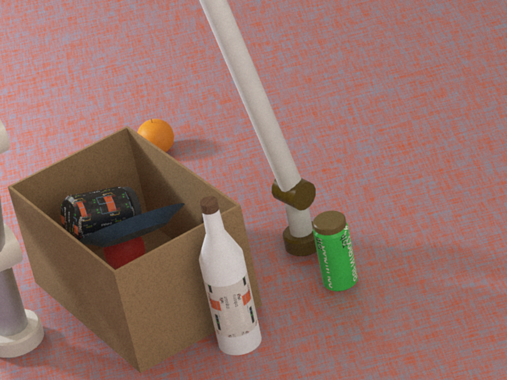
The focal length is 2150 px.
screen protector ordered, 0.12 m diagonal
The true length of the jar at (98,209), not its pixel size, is 0.14 m.
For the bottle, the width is 0.08 m.
